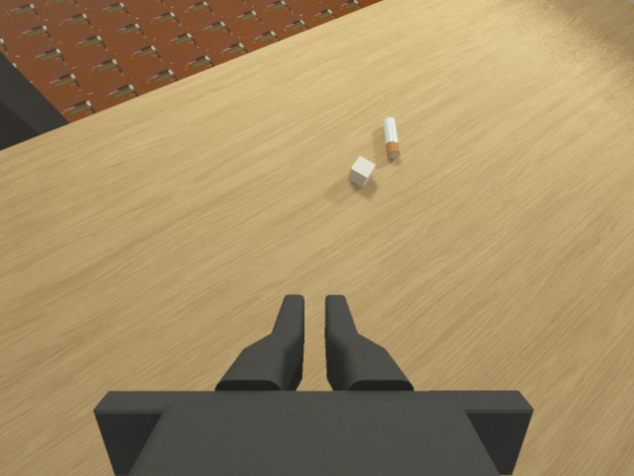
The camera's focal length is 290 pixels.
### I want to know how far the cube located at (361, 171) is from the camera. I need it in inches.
15.6 inches

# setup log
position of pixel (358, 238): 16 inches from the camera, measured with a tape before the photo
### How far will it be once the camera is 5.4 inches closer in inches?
10.6 inches

